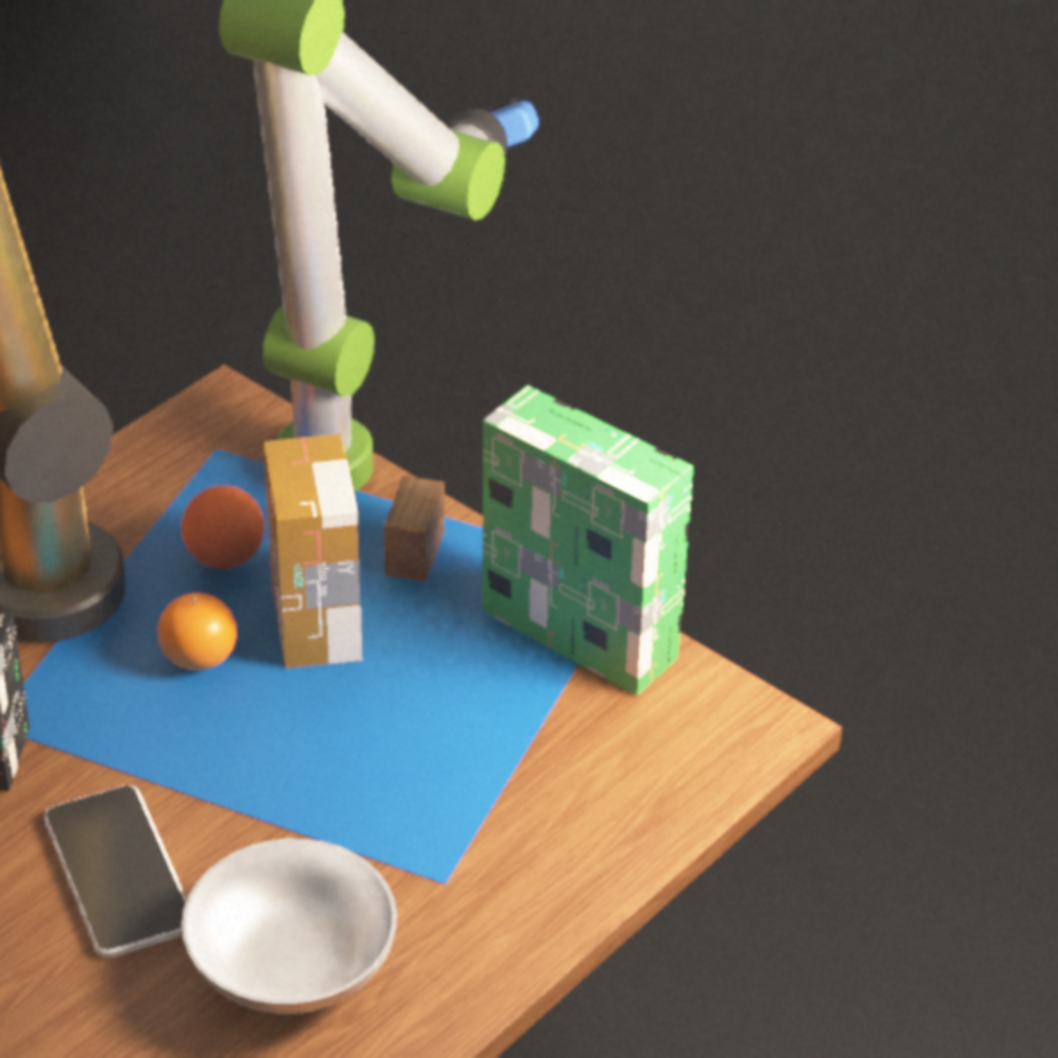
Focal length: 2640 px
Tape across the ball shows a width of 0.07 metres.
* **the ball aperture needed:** 0.07 metres.
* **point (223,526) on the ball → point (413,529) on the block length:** 0.16 metres.
